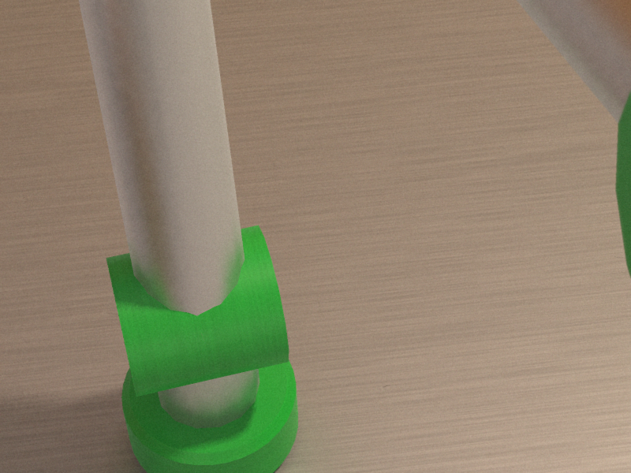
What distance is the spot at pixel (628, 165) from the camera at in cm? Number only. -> 25.5
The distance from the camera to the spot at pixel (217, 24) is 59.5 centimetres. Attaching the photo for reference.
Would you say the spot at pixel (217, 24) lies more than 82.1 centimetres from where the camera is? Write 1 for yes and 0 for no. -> 0
